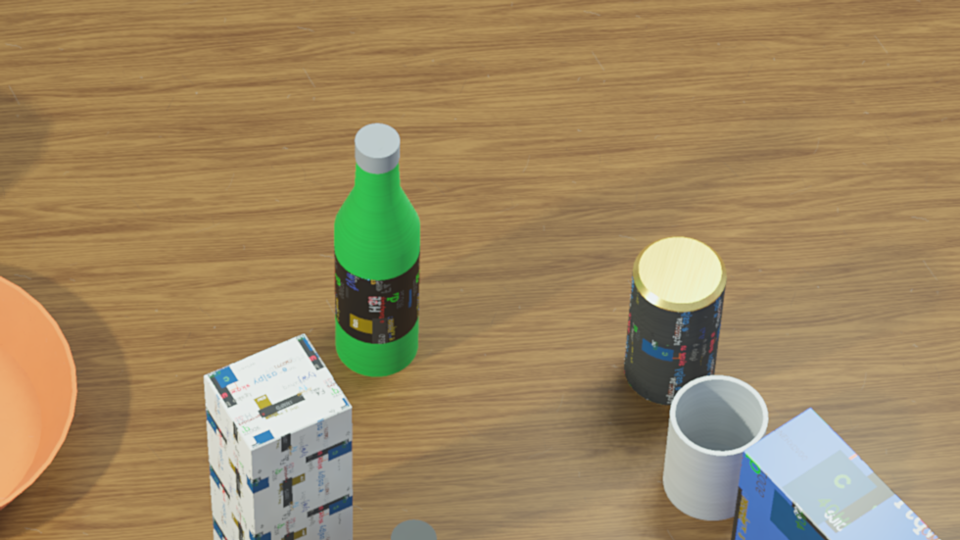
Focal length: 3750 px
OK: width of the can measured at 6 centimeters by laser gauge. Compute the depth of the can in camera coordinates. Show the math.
Physical size: about 6.0 cm (from the question)
Opposite edges: (629, 315), (720, 327)
Apparent size = sqrt((720 - 629)^2 + (327 - 315)^2) = 92 px
Depth = focal length * physical size / apparent size = 3750 * 6.0 / 92 = 244.6 cm
